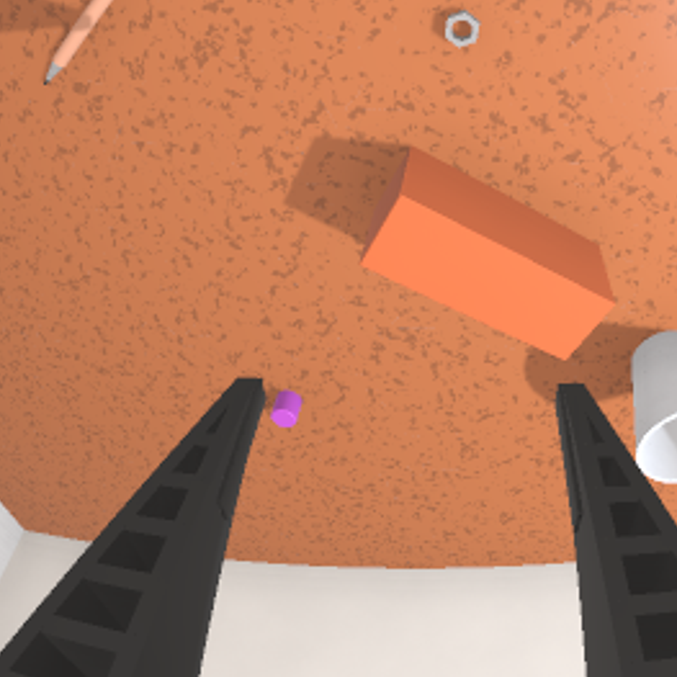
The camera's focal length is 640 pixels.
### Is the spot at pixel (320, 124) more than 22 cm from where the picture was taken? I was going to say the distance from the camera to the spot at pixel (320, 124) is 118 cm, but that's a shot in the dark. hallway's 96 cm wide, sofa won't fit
Yes.

